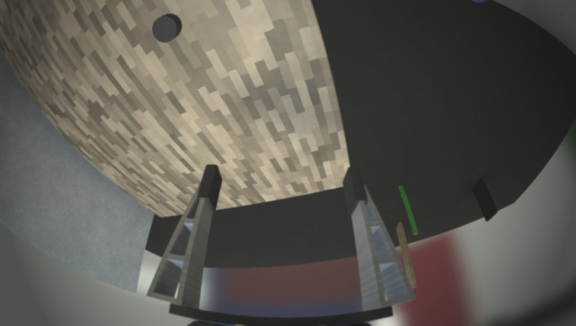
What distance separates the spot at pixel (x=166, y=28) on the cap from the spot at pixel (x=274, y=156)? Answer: Looks like 28.3 centimeters.
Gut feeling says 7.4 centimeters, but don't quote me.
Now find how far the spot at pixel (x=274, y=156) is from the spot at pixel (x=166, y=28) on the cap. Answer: Somewhere around 28.3 centimeters.
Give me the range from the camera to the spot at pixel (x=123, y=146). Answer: About 35.7 centimeters from the camera.
